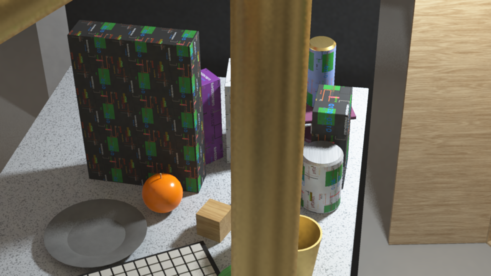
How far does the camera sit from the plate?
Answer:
Measured from the camera, the plate is 1.47 meters away.
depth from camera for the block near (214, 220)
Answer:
In camera coordinates, the block near (214, 220) has a depth of 1.43 meters.
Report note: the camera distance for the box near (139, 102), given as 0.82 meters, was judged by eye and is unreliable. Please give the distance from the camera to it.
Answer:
The camera is separated from the box near (139, 102) by 1.47 meters.
